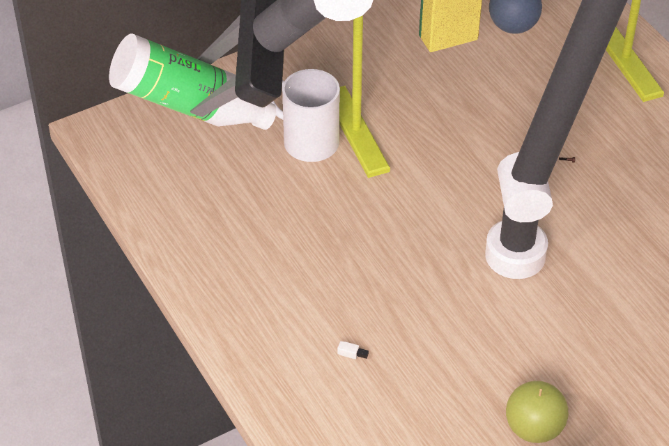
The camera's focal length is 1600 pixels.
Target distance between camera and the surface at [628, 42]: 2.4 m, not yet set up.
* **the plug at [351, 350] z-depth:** 1.8 m.
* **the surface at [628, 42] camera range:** 2.1 m.
